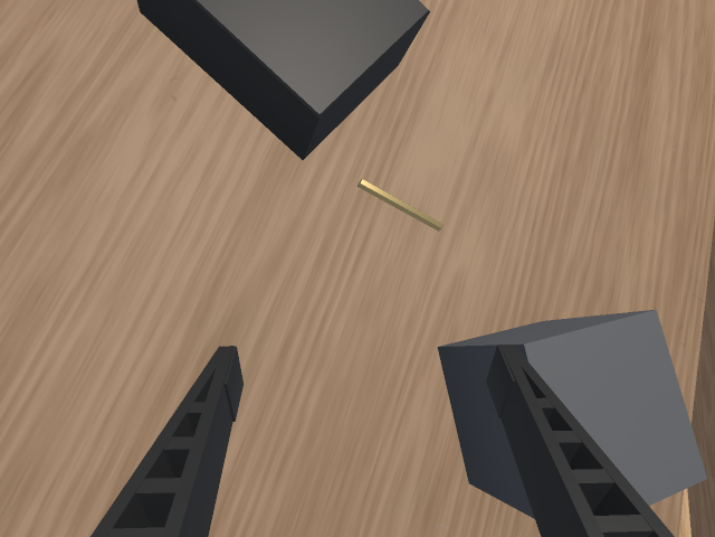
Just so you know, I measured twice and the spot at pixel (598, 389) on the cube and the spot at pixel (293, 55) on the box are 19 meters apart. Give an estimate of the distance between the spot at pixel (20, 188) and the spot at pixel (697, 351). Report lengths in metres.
about 0.34 meters
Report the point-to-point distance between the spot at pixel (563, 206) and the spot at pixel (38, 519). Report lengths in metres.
about 0.267 meters
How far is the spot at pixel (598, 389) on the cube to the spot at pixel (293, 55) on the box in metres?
19 meters can't be right. It looks like about 0.162 meters.
